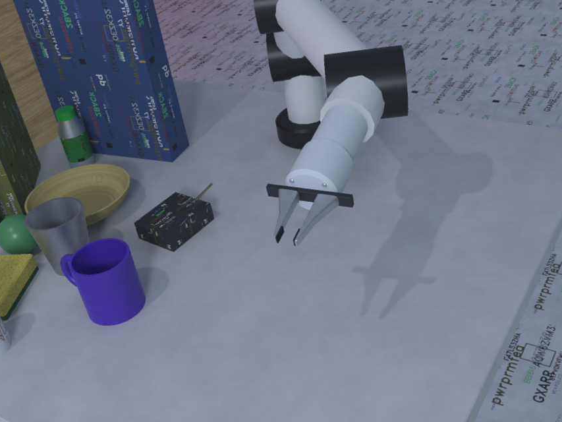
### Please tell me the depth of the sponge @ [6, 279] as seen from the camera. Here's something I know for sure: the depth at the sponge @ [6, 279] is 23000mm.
It looks closer to 910mm, so I'd double-check that 23000mm.

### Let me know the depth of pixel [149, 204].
about 1063mm

